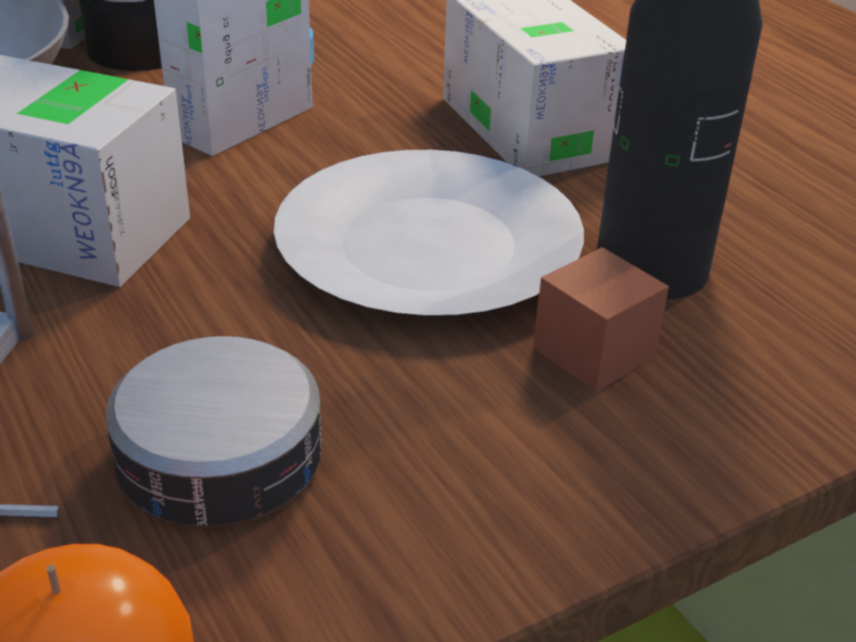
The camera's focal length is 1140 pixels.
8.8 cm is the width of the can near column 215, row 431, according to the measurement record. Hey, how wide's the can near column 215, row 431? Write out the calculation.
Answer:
Actual span = 8.8 cm, as given
There's nothing to calculate: the width is 8.8 cm.
